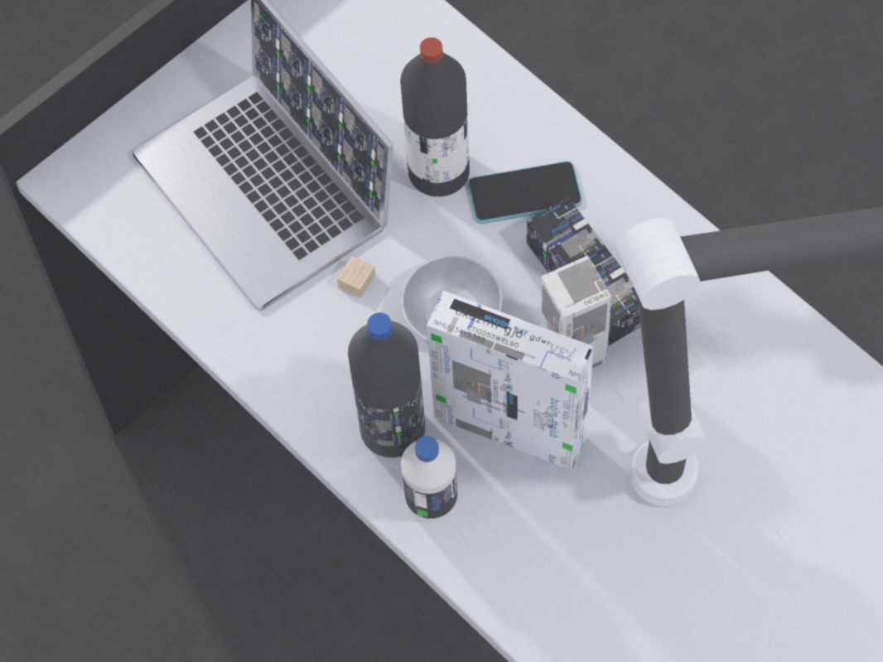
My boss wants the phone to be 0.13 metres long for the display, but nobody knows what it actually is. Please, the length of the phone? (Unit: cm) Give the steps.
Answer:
Depth ≈ 301.2 cm
Opposite edges: (471, 201), (577, 182)
Span in pixels = sqrt((577 - 471)^2 + (201 - 182)^2) = 108 px
Focal length ≈ 2140 px
Real span = depth * span in pixels / focal length = 301.2 * 108 / 2140 = 15.2 cm
